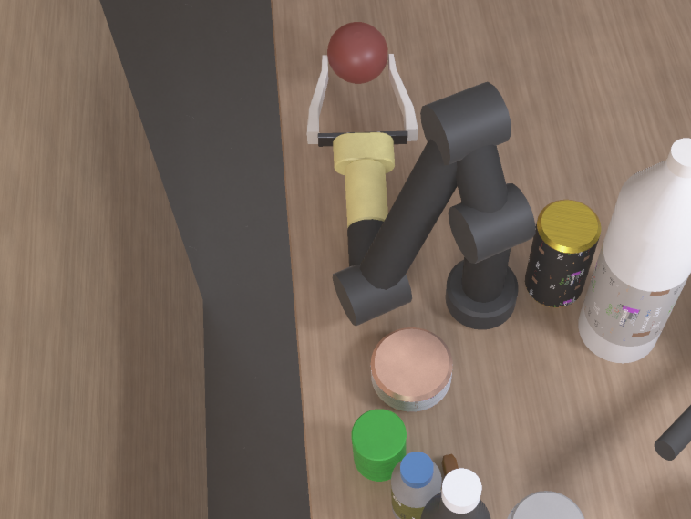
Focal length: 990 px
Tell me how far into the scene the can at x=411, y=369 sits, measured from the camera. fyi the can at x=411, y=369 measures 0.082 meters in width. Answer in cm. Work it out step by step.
True size ≈ 8.2 cm (as stated)
Edge pixels: (371, 369), (451, 369)
Size in pixels = 451 − 371 = 80 px
Depth = focal length × true size / size in pixels = 990 × 8.2 / 80 = 101.5 cm
